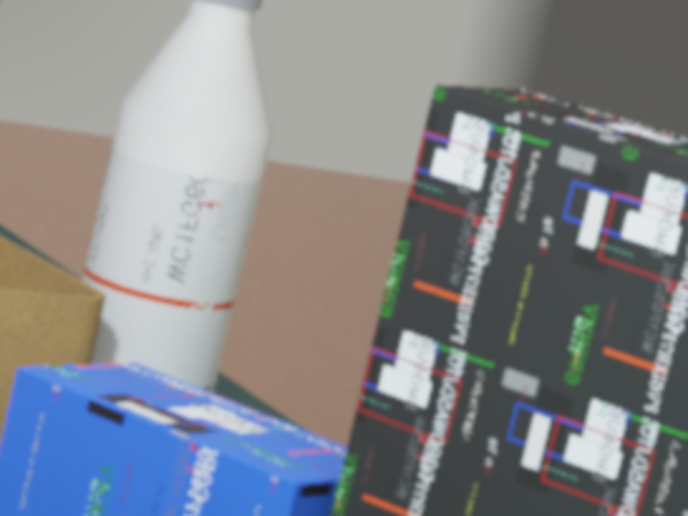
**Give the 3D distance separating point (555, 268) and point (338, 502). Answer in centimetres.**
~11.1 cm.

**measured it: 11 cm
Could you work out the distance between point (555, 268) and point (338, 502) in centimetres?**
11 cm.

